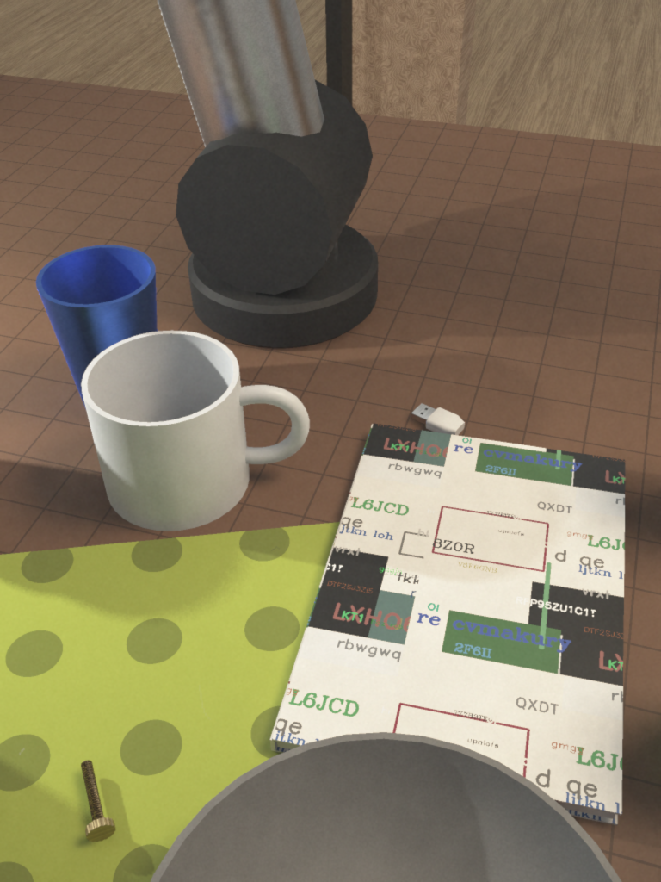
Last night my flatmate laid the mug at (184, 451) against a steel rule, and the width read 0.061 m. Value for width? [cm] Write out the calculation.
Physical size = 6.1 cm (from the question)
No estimate is needed, so the answer is 6.1 cm.
